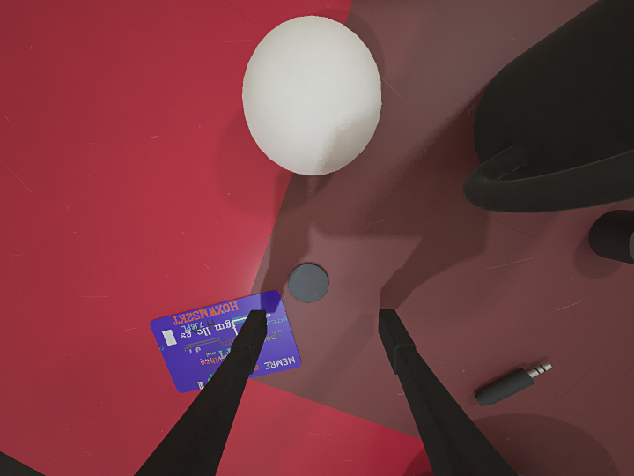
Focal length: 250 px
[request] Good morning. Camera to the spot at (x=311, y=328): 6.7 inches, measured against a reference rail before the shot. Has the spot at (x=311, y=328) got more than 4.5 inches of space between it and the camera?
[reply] yes
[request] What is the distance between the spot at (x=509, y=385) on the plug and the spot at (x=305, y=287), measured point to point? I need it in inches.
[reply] 5.9
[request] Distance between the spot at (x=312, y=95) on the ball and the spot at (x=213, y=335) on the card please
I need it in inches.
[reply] 6.3
